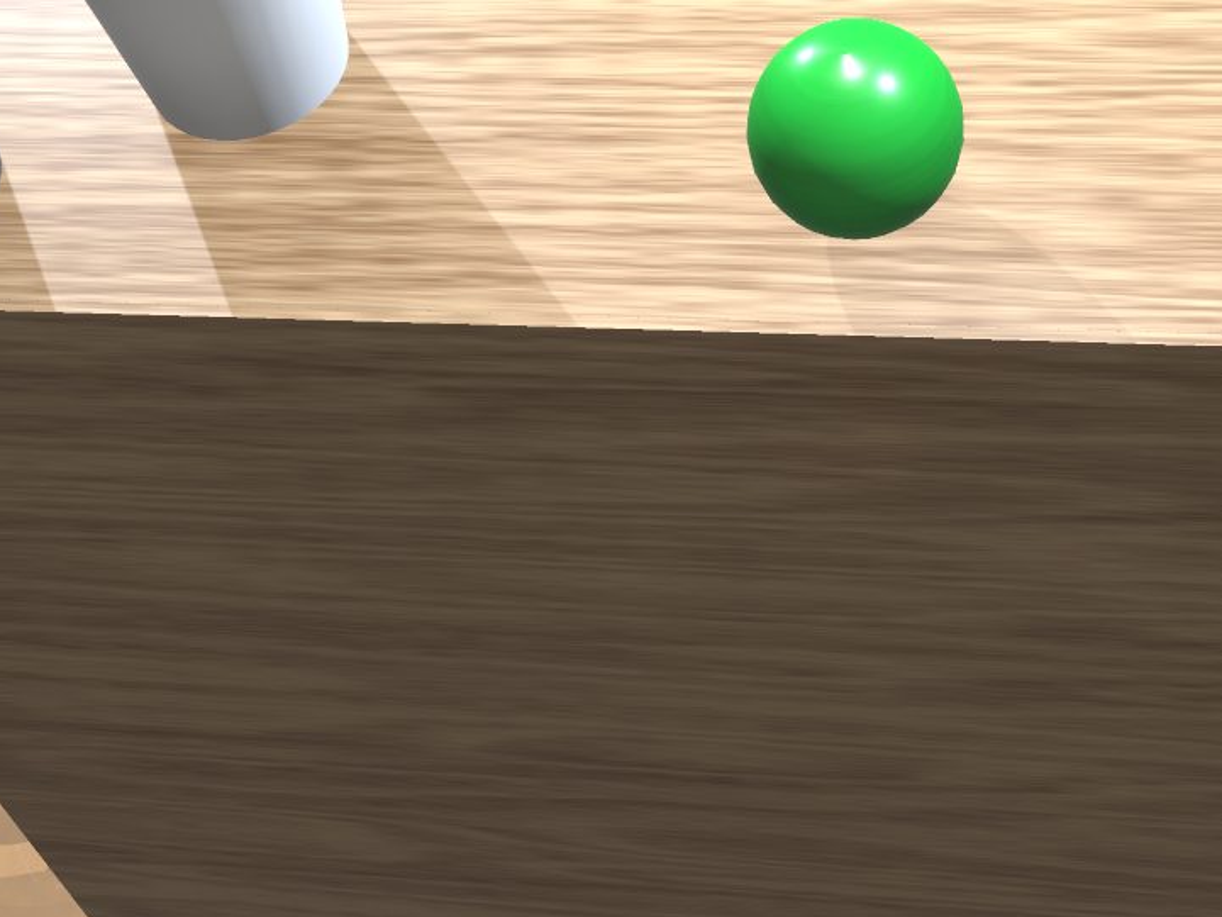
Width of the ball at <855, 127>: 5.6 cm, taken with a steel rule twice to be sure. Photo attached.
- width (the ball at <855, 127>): 5.6 cm
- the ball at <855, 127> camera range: 64.9 cm
